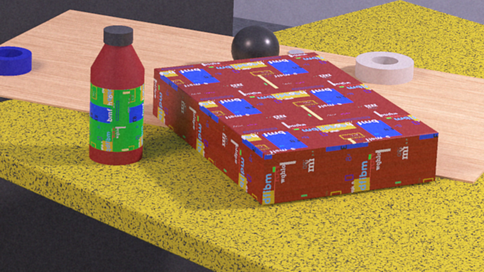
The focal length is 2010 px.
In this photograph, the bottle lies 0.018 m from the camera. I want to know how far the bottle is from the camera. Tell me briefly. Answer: That 0.018 m doesn't fit this picture. I'd estimate 2.02 m.
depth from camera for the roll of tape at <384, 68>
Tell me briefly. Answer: Around 2.33 m.
